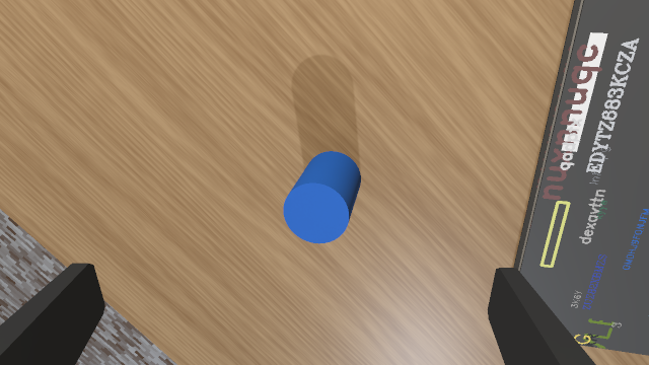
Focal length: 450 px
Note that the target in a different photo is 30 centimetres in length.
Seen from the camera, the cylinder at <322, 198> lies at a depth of 17.1 centimetres.
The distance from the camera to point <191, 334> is 26.3 centimetres.
